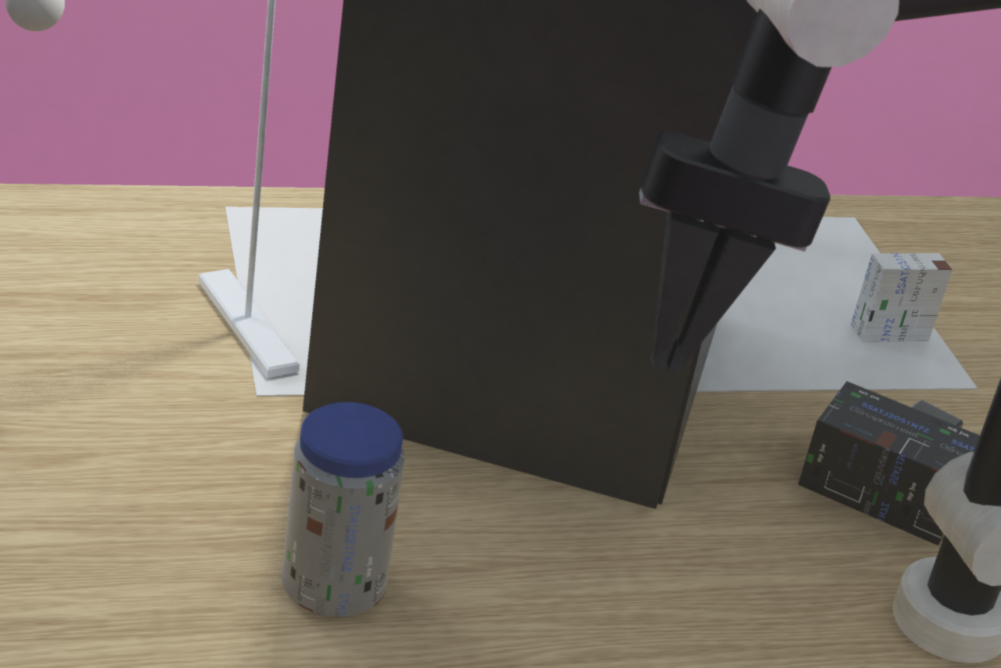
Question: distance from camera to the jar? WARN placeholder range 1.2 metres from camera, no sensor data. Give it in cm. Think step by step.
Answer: Real span ≈ 15.7 cm
Edge pixels: (326, 615), (356, 402)
Apparent span = √((356 - 326)² + (615 - 402)²) = 215 px
Focal length ≈ 1770 px
Distance = focal length × real span / apparent span = 1770 × 15.7 / 215 = 129.3 cm
